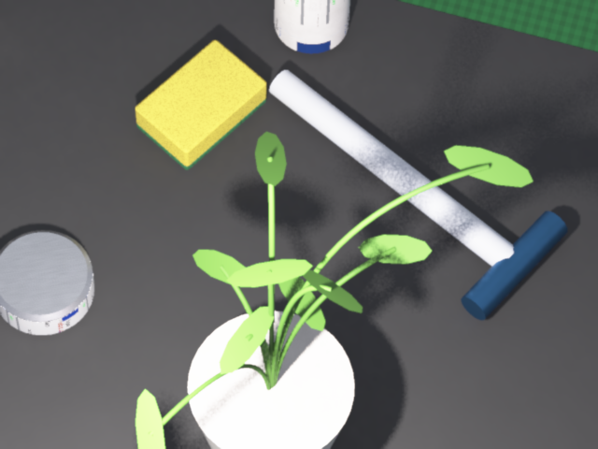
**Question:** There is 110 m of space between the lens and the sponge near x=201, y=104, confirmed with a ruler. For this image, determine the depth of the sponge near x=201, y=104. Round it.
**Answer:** Roughly 2.1 m. The 110 m figure must have the wrong number or unit.

